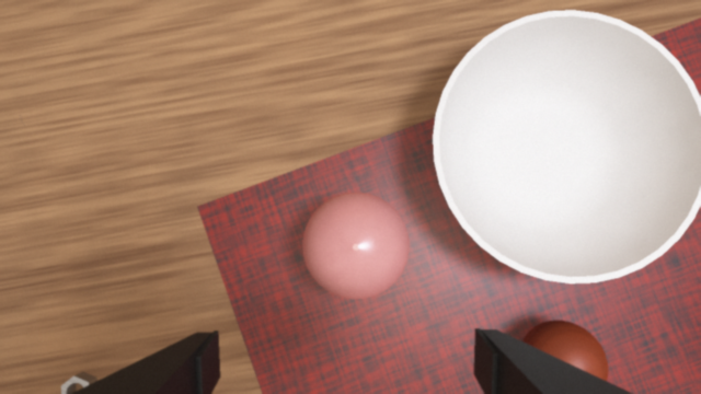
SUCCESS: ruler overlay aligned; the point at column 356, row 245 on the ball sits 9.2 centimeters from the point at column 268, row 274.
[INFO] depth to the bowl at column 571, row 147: 29.6 centimeters
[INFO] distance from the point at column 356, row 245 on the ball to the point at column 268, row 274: 9.2 centimeters
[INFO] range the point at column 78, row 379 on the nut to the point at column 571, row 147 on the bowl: 36.7 centimeters
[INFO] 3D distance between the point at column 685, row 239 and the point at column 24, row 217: 46 centimeters
